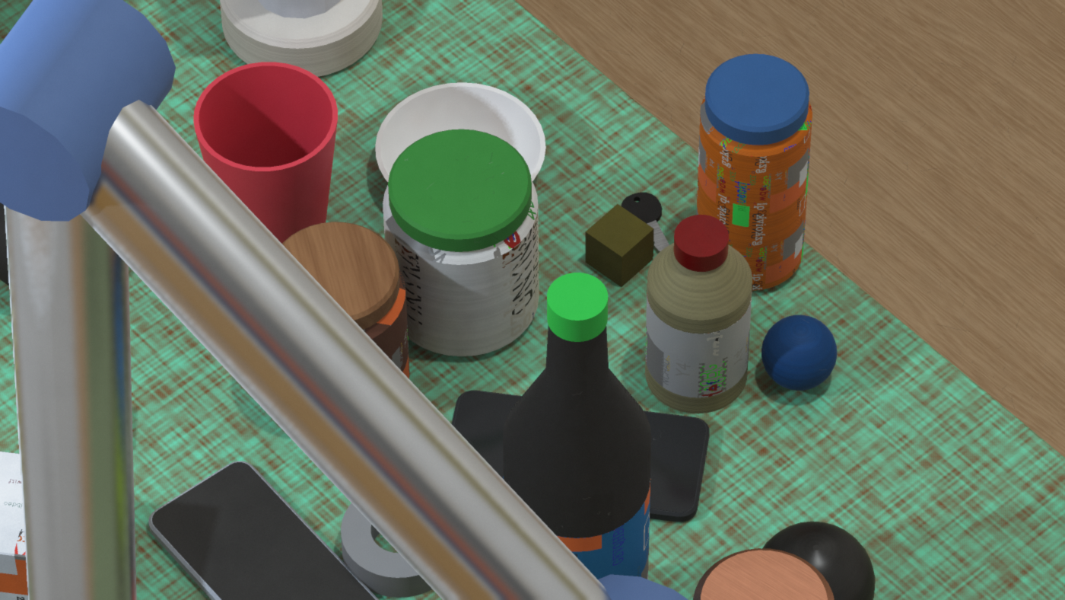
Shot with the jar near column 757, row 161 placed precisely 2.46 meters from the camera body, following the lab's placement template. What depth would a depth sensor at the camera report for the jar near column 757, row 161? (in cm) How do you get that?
Depth ≈ 246.0 cm, as given
There's nothing to calculate: the depth is 246.0 cm.
